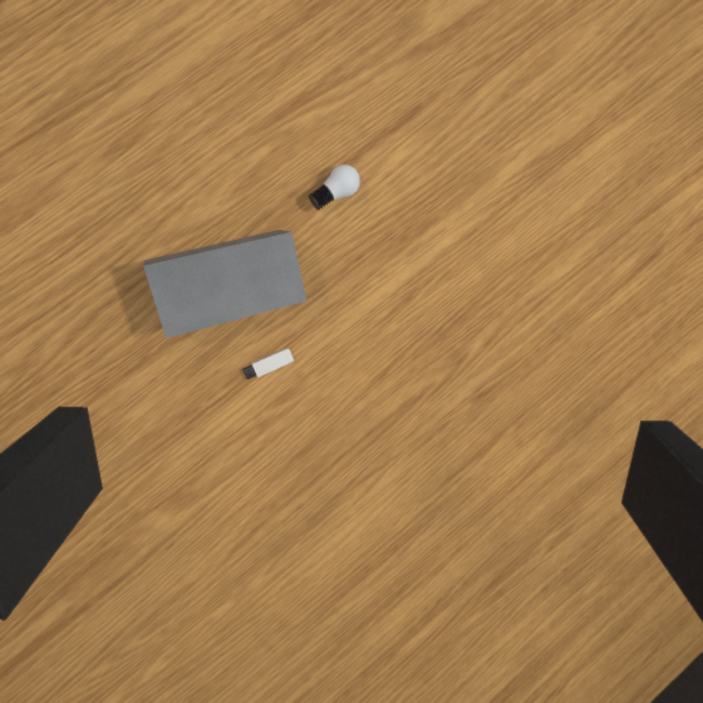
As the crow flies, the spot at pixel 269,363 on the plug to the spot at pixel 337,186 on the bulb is 4.8 inches.
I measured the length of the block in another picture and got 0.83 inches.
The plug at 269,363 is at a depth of 14.4 inches.
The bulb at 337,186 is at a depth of 13.4 inches.
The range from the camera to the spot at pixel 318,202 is 13.4 inches.
